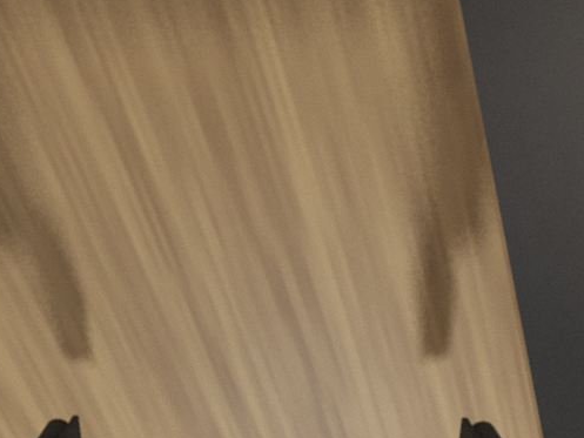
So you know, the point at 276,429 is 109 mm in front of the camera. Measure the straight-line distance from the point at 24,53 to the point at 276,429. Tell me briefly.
I get 94 mm.
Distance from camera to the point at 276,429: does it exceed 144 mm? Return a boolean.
false
